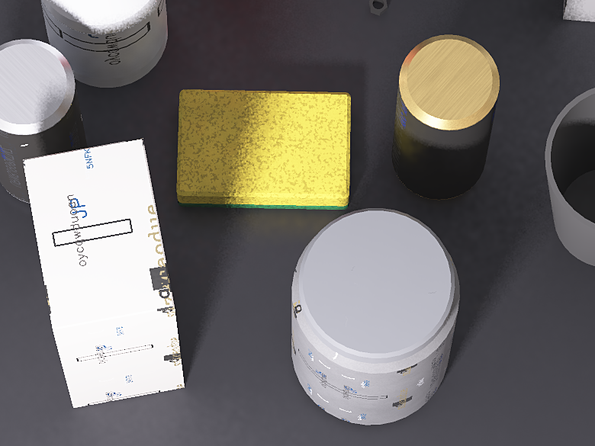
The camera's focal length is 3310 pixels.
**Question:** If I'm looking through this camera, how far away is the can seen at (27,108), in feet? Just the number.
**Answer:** 5.7

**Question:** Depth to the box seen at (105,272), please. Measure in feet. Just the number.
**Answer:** 5.5

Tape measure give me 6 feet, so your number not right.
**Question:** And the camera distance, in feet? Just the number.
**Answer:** 6

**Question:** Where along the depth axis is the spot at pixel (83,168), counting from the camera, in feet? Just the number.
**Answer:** 6.1

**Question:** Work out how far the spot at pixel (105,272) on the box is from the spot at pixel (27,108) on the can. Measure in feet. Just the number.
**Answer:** 0.4

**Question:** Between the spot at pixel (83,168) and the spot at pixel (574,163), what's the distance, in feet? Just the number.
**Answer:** 1.1

